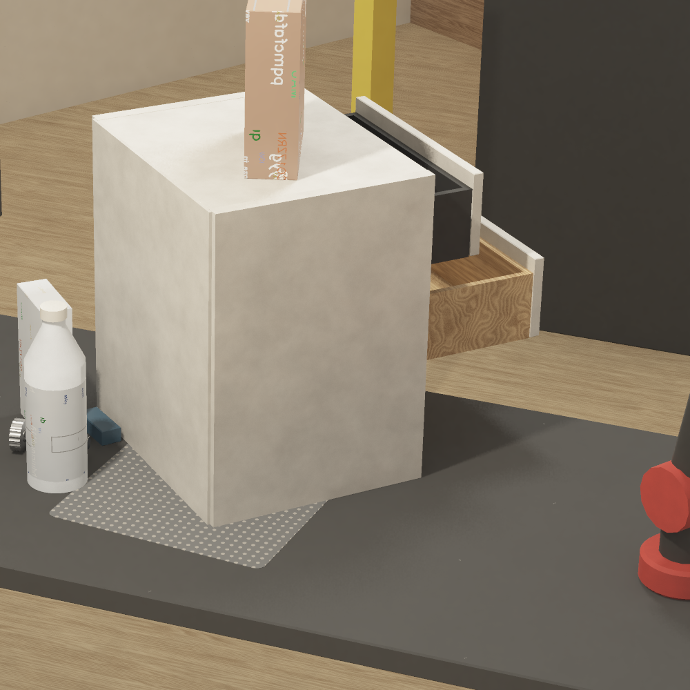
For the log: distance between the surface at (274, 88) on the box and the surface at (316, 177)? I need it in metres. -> It's about 0.11 m.
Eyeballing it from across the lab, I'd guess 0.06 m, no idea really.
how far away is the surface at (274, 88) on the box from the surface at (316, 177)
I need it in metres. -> Roughly 0.11 m.
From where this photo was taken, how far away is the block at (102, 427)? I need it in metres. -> Looks like 2.96 m.
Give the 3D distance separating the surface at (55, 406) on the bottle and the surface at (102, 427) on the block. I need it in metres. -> Straight line: 0.16 m.
